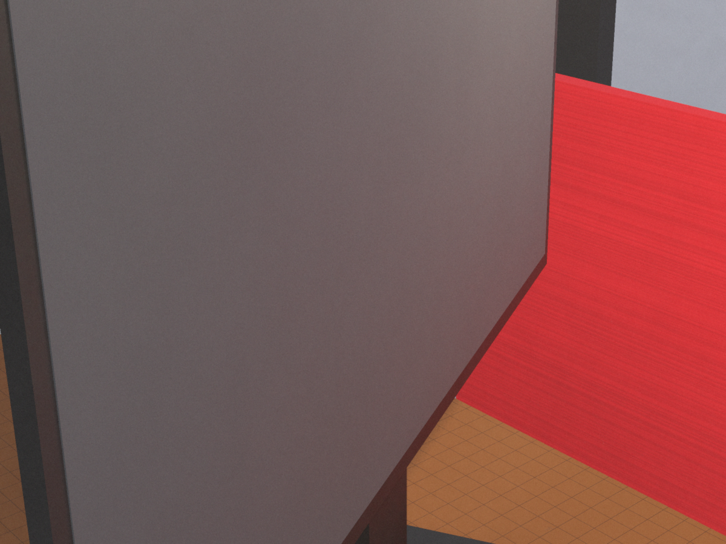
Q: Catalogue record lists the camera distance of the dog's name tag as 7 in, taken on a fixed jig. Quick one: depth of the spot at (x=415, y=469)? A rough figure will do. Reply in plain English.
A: Looks like 35 in.
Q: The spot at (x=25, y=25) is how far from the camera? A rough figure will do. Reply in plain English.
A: Somewhere near 12 in.
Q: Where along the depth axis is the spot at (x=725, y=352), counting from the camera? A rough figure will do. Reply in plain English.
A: It's roughly 48 in from the lens.
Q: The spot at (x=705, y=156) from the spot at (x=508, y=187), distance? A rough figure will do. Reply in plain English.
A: It's about 18 in.
